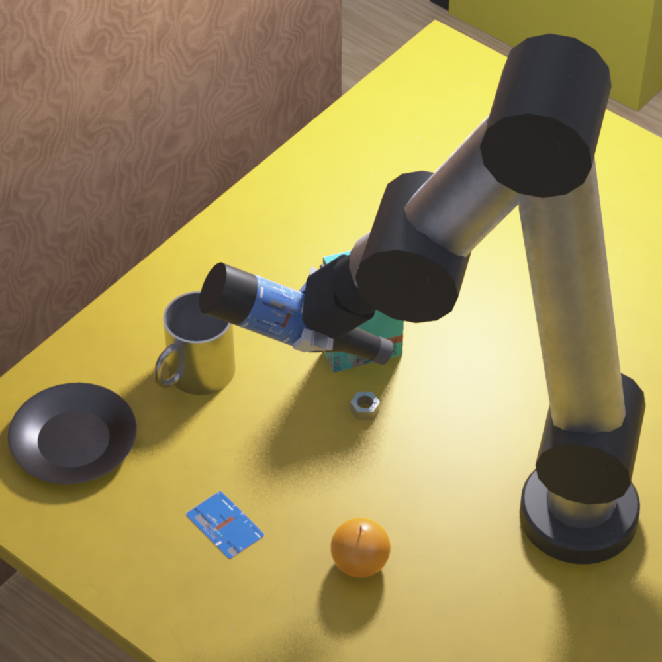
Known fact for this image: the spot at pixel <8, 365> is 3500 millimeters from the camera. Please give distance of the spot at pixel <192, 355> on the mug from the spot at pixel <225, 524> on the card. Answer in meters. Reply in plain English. It comes to 0.27 m.
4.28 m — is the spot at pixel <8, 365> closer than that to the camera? Yep.
